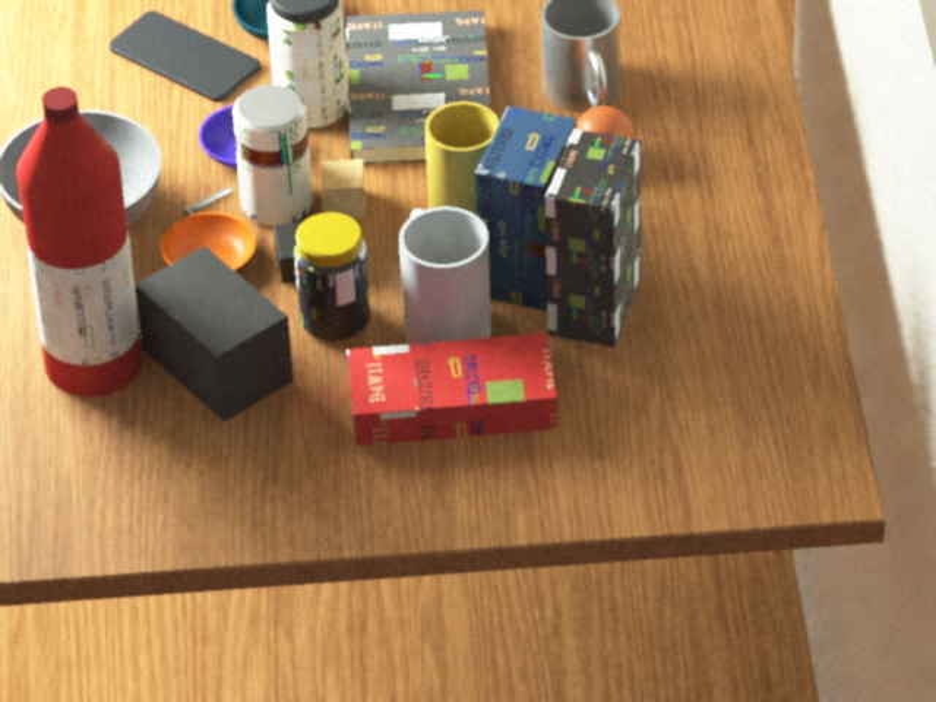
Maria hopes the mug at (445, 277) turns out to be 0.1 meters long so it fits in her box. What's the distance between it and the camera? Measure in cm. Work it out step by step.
True size ≈ 11.7 cm
Opposite edges: (442, 207), (449, 339)
Size in pixels = √((449 − 442)² + (339 − 207)²) = 132 px
Focal length ≈ 3980 px
Depth = focal length × true size ÷ size in pixels = 3980 × 11.7 ÷ 132 = 352.8 cm
